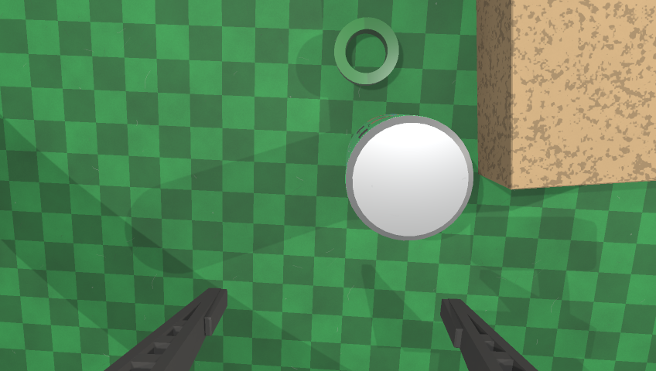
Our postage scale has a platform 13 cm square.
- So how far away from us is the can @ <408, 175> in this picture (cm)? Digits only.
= 23.9
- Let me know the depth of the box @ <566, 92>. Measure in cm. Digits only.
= 26.3
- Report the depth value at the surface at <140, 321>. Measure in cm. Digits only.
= 38.4
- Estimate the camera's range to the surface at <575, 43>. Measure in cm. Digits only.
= 25.8
